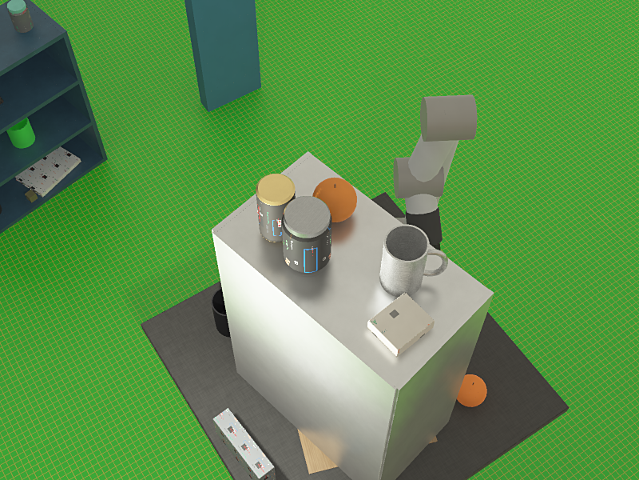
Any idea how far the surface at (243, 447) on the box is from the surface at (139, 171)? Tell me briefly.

About 6 ft apart.

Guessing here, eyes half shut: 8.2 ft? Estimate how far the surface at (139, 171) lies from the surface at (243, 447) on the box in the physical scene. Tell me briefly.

Estimated: 6 ft.

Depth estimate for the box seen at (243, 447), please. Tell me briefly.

Around 6.1 ft.

